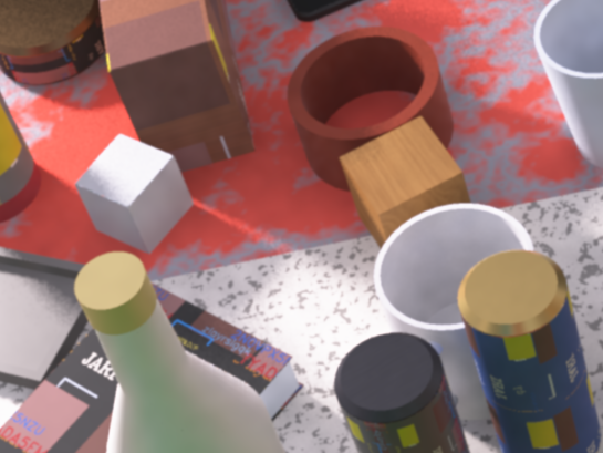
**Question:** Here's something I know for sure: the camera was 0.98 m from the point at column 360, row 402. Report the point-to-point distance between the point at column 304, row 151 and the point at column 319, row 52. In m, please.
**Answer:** 0.061 m

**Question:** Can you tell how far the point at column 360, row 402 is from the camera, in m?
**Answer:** 0.98 m

